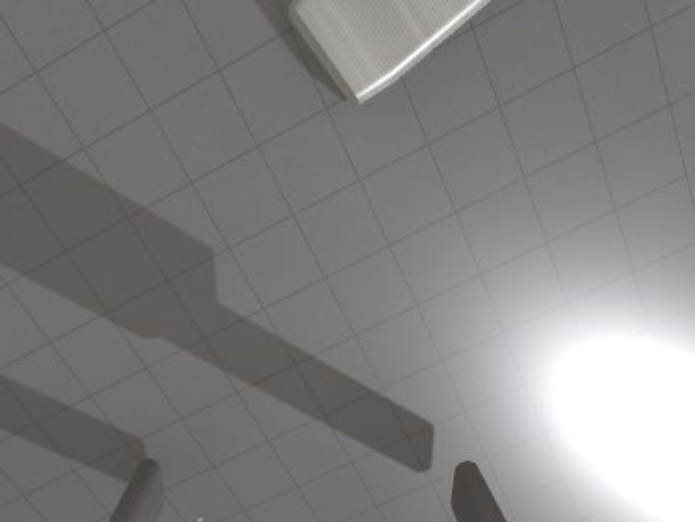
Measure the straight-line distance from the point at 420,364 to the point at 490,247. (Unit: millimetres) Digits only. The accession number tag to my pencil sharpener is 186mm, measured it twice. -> 27
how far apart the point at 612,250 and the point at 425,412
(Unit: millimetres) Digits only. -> 47
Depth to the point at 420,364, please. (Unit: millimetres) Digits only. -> 95
